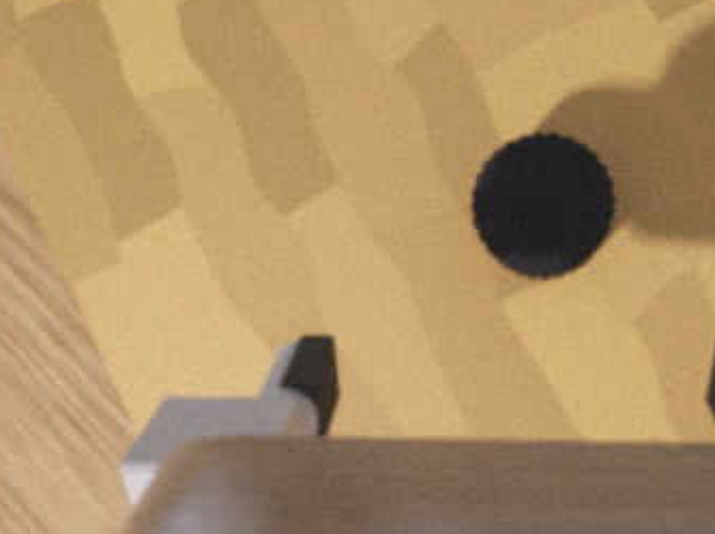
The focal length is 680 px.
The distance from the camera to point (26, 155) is 26 centimeters.
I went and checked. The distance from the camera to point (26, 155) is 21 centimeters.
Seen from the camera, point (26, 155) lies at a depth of 21 centimeters.
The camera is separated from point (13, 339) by 21 centimeters.
